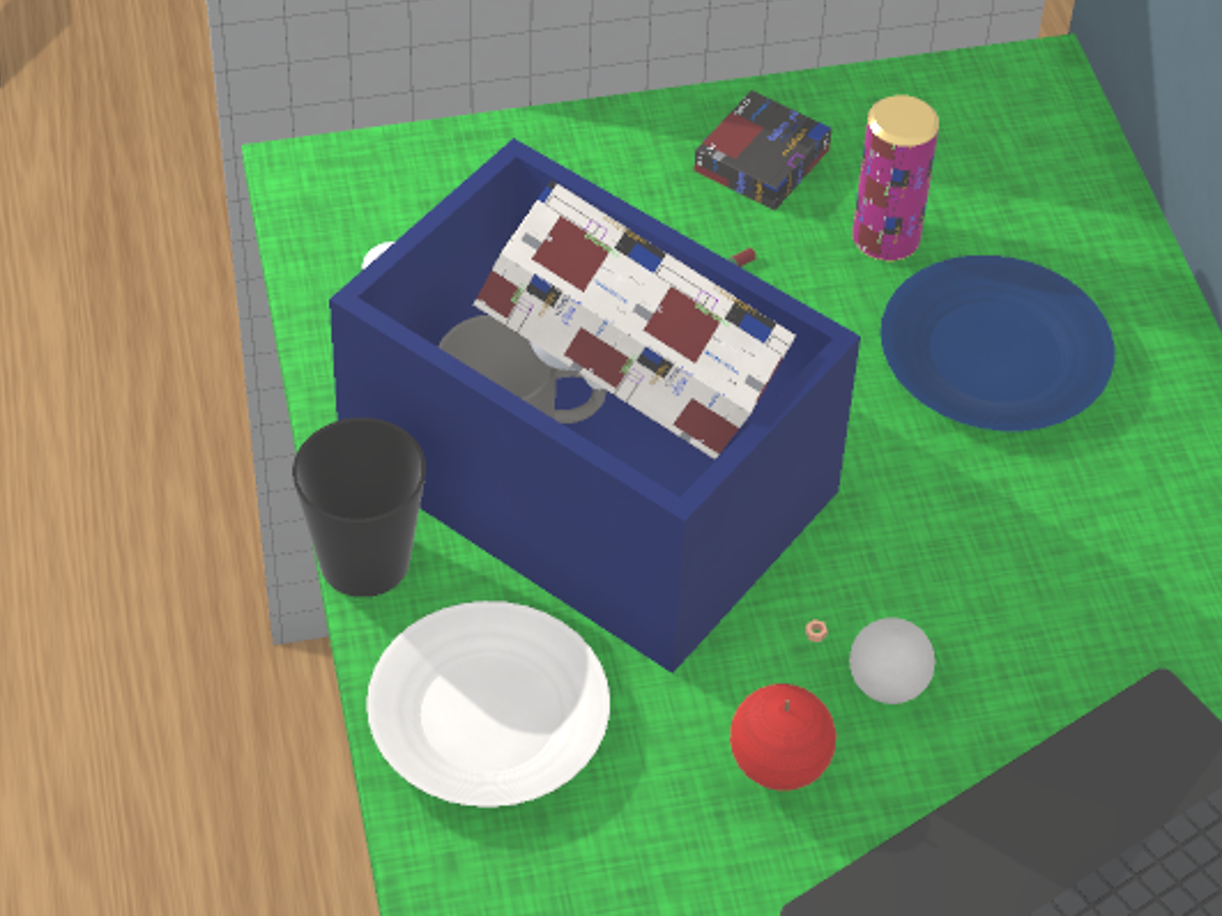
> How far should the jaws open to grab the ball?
0.05 m.
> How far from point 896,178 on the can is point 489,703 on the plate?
0.51 m.
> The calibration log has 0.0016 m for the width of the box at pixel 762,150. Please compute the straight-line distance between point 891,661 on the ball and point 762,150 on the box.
0.5 m.
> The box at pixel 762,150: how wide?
Roughly 0.08 m. The 0.0016 m figure must have the wrong number or unit.
